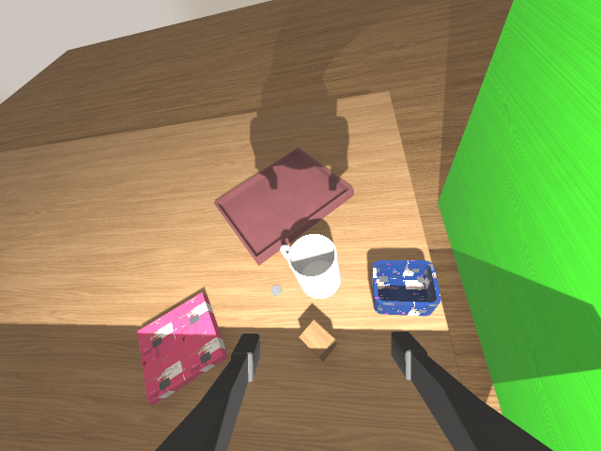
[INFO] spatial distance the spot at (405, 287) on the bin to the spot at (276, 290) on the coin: 9.6 inches
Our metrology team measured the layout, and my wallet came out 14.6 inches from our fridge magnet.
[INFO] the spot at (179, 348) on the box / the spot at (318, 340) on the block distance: 10.2 inches
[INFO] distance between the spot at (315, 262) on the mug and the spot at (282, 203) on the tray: 7.4 inches
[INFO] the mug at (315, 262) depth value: 20.9 inches
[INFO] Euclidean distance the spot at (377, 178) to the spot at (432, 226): 28.9 inches
